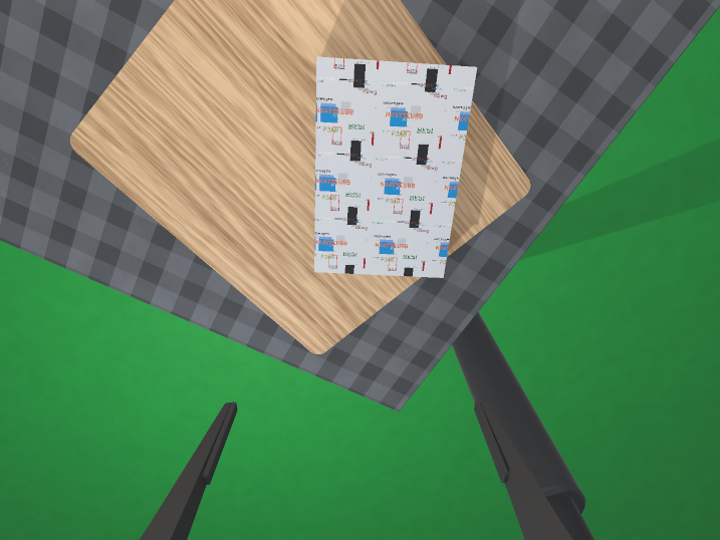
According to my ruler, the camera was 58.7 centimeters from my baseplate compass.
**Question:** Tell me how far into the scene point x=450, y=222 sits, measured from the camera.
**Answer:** 34.7 centimeters

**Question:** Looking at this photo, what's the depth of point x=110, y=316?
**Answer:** 128 centimeters

